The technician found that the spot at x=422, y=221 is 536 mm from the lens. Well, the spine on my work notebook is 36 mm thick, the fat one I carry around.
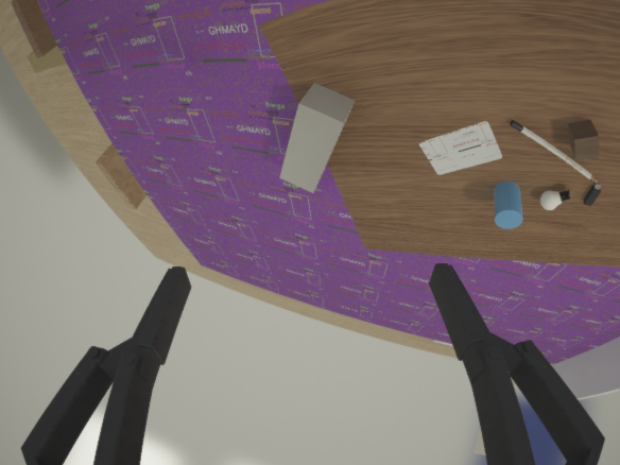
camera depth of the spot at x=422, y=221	536 mm
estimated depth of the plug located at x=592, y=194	308 mm
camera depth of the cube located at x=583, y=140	241 mm
